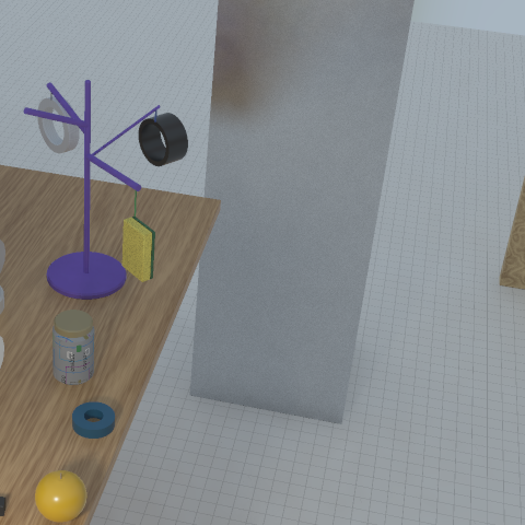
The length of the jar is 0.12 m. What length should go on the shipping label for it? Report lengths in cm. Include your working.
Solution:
Physical size ≈ 12.0 cm, as given
There's nothing to calculate: the length is 12.0 cm.
